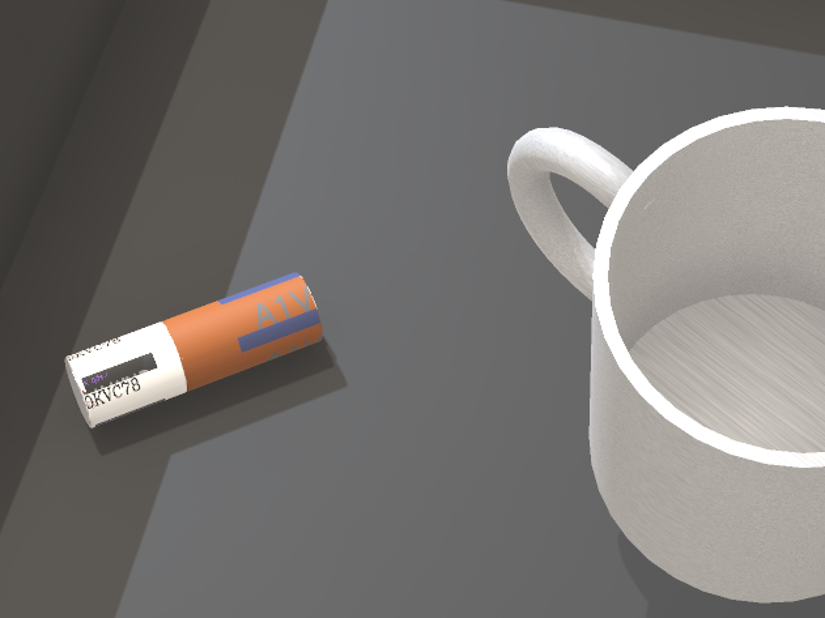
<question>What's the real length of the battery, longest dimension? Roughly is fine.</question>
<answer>Approx. 7 cm.</answer>
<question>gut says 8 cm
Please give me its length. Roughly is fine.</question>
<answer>Approx. 7 cm.</answer>
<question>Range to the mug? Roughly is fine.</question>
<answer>Approx. 49 cm.</answer>
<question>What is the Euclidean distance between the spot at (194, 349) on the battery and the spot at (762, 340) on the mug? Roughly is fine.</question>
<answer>Approx. 16 cm.</answer>
